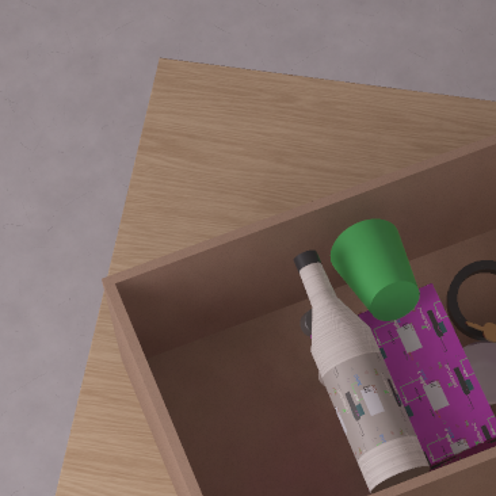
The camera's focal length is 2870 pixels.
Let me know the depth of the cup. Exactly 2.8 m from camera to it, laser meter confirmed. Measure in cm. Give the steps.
Depth ≈ 280.0 cm (given)
There's nothing to calculate: the depth is 280.0 cm.
